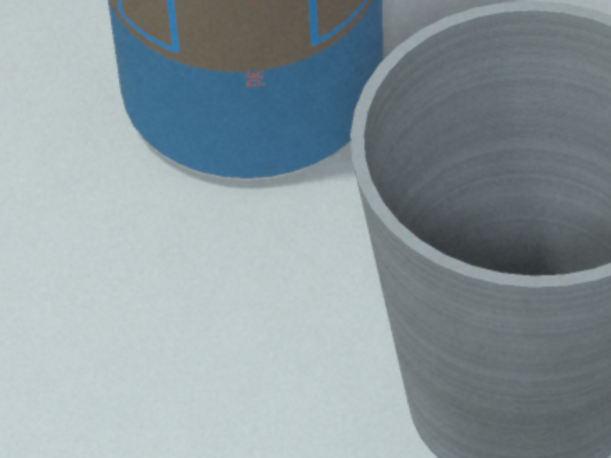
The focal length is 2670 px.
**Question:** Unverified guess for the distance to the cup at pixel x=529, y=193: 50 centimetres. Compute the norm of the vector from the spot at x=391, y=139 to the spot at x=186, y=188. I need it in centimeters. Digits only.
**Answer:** 11.6

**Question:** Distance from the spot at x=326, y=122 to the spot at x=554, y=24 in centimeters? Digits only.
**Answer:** 10.6

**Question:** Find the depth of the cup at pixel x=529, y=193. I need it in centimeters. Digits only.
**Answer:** 67.3

